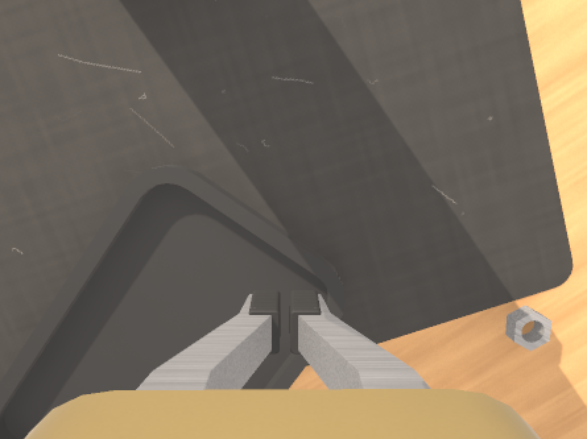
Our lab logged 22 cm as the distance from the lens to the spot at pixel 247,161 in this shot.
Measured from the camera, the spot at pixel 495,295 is 23.7 cm away.
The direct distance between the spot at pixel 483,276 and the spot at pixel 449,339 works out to 3.7 cm.
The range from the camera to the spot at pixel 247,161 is 22 cm.
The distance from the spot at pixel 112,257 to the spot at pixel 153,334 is 4.2 cm.
